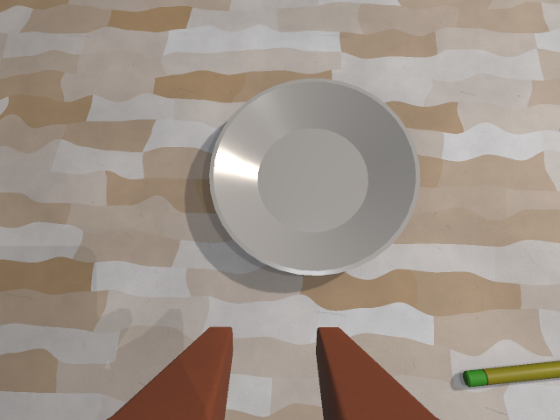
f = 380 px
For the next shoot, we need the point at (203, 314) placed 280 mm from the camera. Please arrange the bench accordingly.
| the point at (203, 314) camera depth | 265 mm |
